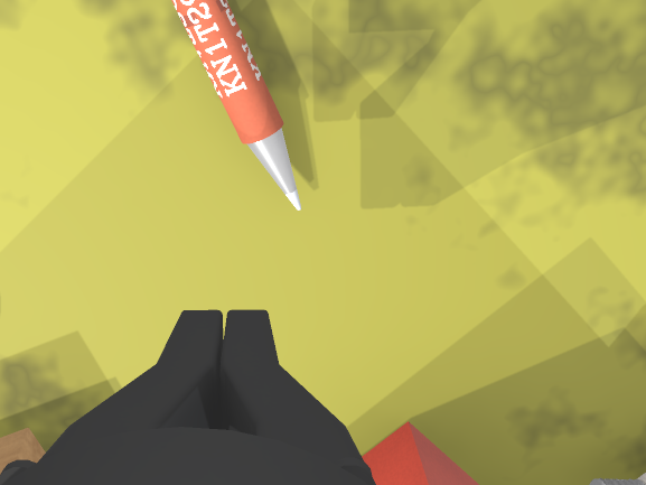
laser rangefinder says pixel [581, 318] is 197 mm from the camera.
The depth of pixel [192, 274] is 181 mm.
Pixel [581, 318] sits 197 mm from the camera.
